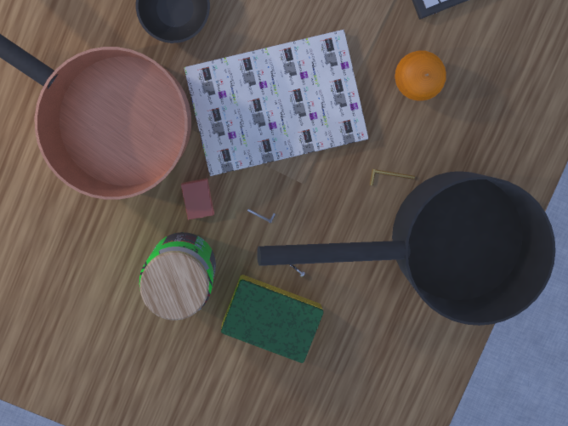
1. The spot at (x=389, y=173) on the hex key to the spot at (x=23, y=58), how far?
0.453 m
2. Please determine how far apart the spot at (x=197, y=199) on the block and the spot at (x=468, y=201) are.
0.336 m
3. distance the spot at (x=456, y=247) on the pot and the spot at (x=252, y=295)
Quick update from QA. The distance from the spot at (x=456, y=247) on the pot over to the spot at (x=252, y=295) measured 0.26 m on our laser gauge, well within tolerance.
0.26 m
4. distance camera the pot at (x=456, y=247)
0.99 m
